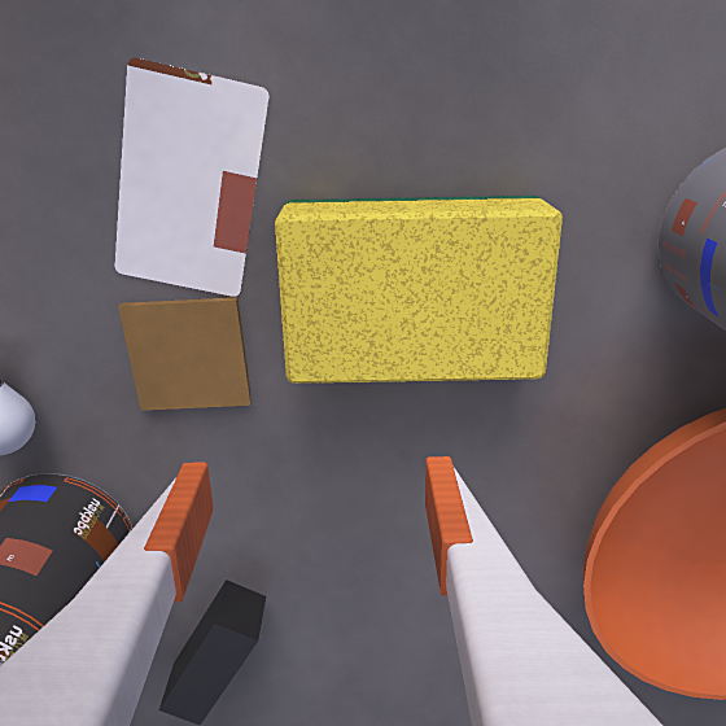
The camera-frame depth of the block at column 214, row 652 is 32.9 cm.
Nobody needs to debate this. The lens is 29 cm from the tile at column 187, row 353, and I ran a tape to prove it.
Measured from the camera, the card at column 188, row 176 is 26.2 cm away.
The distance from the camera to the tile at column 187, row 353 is 29 cm.
